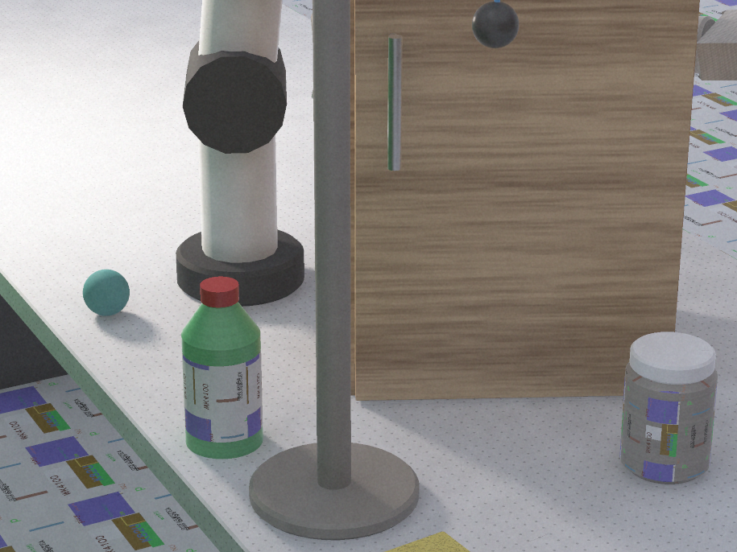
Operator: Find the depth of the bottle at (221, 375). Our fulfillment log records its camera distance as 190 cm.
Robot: Along the camera's viewing axis, the bottle at (221, 375) is 190 cm out.
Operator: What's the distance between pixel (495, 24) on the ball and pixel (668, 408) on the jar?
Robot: The vector from pixel (495, 24) on the ball to pixel (668, 408) on the jar has a length of 47 cm.
